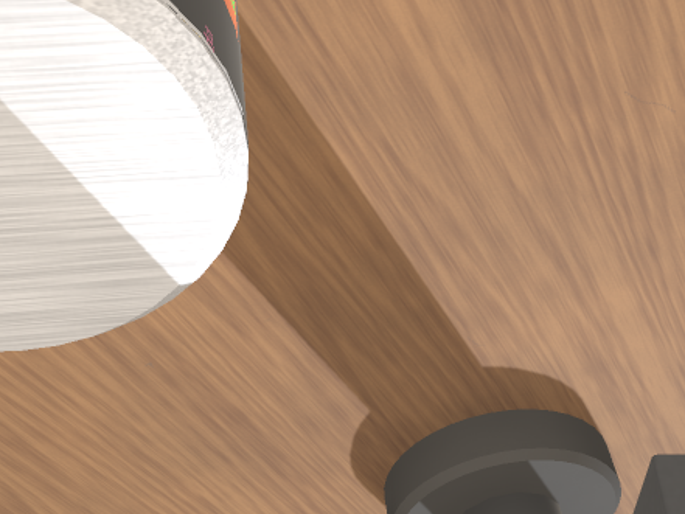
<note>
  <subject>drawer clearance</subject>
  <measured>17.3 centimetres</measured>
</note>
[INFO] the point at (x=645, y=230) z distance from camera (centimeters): 32.1
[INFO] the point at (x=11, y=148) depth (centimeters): 13.3
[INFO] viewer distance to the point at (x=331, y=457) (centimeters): 39
